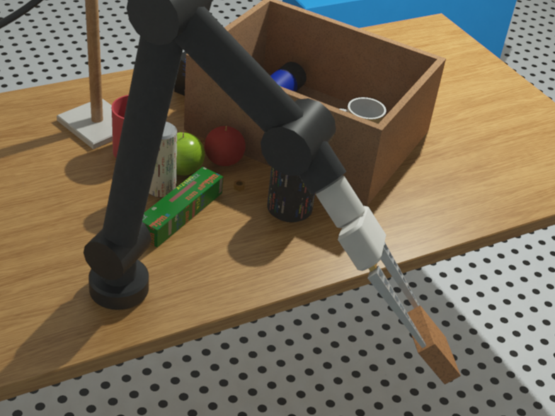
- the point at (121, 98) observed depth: 162 centimeters
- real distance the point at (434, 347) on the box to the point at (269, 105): 36 centimeters
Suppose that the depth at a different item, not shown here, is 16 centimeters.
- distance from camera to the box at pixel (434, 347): 109 centimeters
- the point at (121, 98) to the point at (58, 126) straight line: 16 centimeters
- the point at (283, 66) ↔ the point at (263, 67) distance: 9 centimeters
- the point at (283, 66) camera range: 184 centimeters
